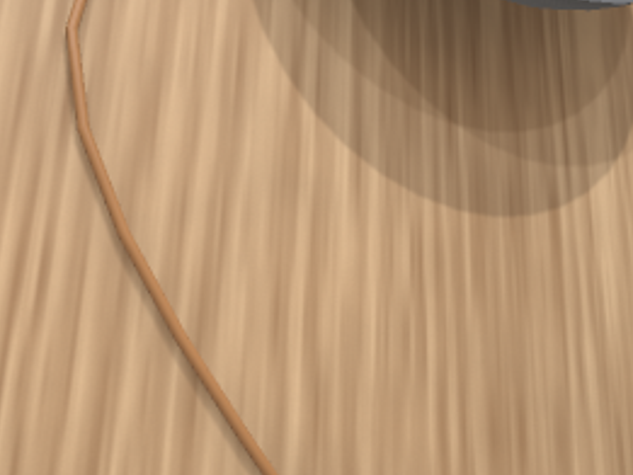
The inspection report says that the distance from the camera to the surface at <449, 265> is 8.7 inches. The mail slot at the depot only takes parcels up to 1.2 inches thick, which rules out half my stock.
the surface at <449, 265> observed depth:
8.7 inches.
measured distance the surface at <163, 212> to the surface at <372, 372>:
3.1 inches.
